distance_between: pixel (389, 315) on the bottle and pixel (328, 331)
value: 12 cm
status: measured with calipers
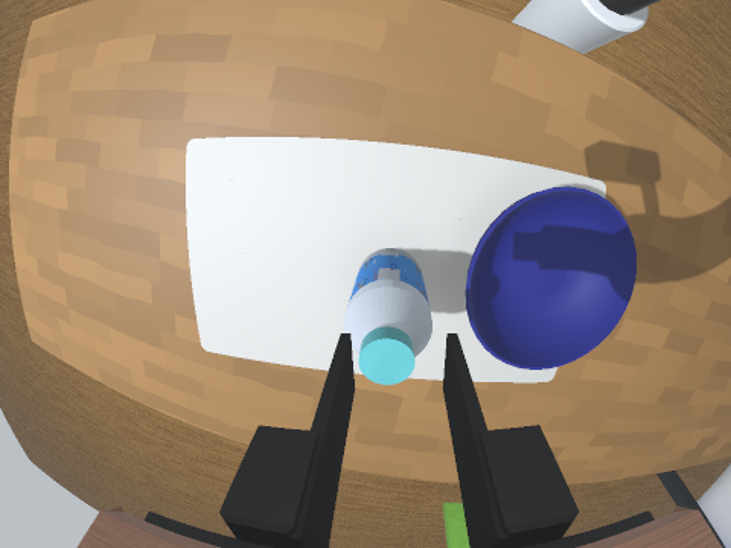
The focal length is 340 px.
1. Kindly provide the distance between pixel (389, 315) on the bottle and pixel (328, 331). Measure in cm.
12 cm
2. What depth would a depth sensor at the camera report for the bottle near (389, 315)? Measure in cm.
~16 cm
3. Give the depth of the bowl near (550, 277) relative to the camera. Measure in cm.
~24 cm
